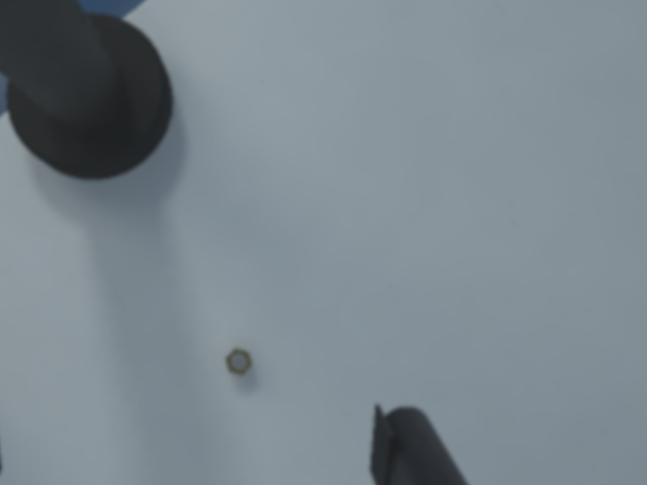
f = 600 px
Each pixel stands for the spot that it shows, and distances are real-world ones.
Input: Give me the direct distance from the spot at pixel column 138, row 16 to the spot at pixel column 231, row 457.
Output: The vector from the spot at pixel column 138, row 16 to the spot at pixel column 231, row 457 has a length of 10 inches.
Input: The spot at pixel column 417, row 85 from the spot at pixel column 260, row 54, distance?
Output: The segment joining the spot at pixel column 417, row 85 and the spot at pixel column 260, row 54 has a length of 3.5 inches.
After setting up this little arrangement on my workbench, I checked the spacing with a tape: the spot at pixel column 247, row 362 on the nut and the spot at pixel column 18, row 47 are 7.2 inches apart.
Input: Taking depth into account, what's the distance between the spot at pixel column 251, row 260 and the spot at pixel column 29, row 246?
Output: Measured in 3D, the distance from the spot at pixel column 251, row 260 to the spot at pixel column 29, row 246 is 4.9 inches.
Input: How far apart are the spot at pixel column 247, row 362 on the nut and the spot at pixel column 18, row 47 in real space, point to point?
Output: The spot at pixel column 247, row 362 on the nut and the spot at pixel column 18, row 47 are 7.2 inches apart.
